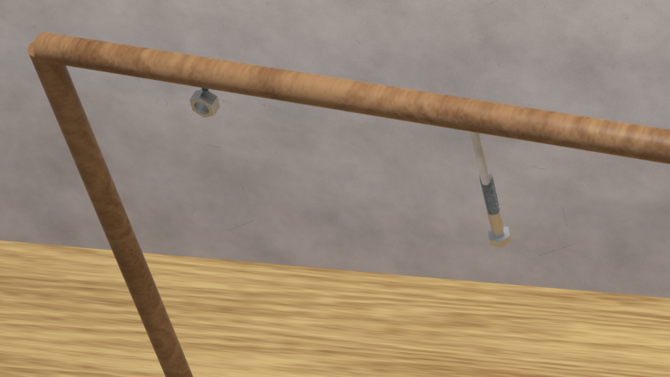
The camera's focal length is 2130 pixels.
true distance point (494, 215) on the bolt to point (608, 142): 0.077m.
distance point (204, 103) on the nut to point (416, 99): 0.091m.
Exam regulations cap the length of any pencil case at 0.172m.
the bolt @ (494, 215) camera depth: 0.785m.
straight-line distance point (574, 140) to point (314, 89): 0.1m.
